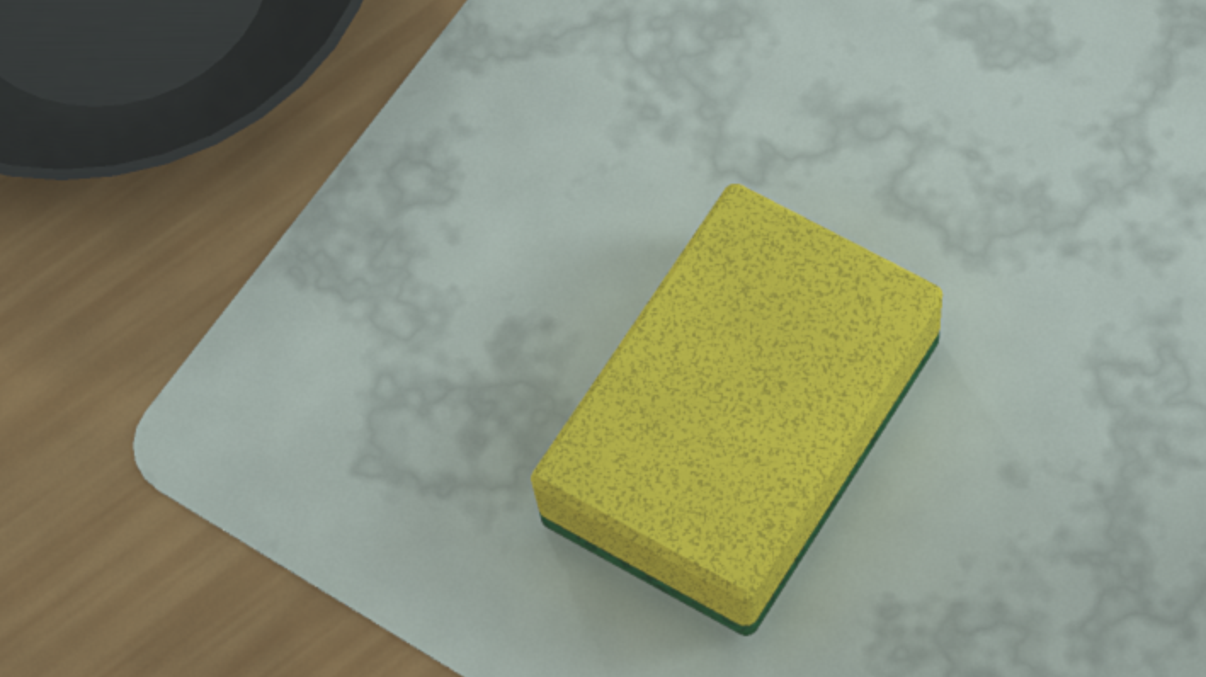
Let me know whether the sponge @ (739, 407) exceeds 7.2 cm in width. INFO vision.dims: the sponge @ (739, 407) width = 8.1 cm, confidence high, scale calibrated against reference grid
Yes.

